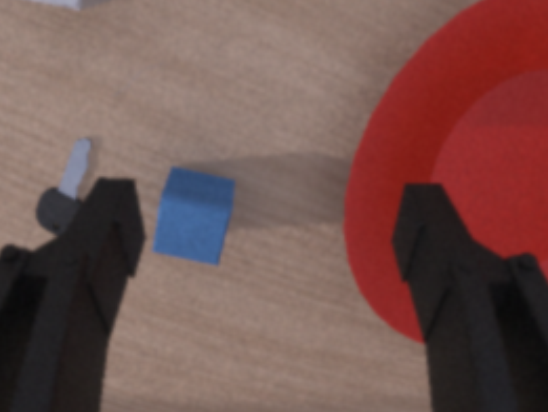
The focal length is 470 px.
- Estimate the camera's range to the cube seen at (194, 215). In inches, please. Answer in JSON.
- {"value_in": 6.4}
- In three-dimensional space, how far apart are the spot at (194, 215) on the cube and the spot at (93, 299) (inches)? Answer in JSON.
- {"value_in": 2.9}
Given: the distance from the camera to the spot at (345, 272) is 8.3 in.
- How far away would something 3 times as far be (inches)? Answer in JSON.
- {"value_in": 24.9}
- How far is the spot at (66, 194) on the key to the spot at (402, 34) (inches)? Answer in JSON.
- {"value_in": 5.9}
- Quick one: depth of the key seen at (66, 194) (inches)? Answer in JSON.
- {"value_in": 7.2}
